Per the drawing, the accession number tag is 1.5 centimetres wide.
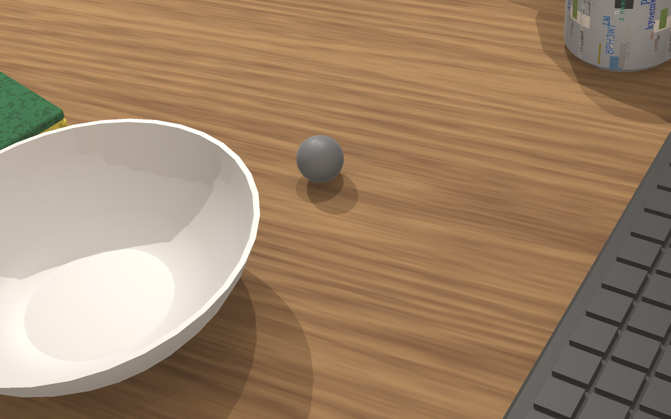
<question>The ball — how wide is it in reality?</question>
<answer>2.6 centimetres</answer>
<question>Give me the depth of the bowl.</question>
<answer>52.3 centimetres</answer>
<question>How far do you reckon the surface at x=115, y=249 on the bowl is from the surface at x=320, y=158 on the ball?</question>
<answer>12.1 centimetres</answer>
